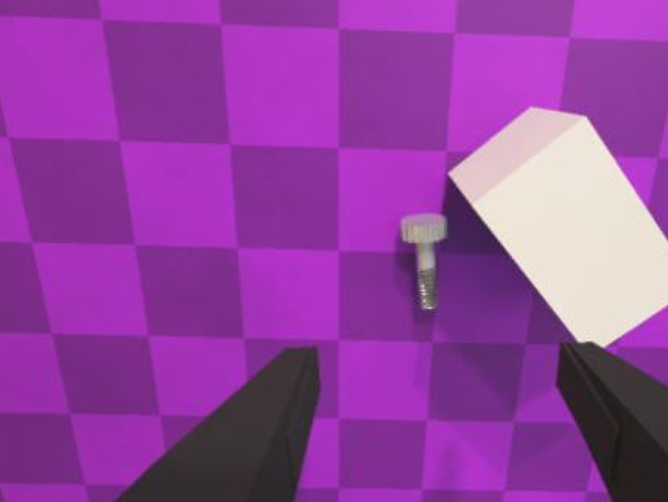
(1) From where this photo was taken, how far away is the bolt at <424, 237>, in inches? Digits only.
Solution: 7.7
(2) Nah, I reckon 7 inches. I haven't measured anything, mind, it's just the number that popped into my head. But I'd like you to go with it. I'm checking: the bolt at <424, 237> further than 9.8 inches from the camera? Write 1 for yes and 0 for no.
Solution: 0
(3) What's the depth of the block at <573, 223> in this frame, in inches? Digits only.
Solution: 5.9
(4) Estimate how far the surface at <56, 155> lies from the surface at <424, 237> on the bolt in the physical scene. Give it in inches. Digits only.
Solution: 6
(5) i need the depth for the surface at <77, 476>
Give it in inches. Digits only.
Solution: 10.7
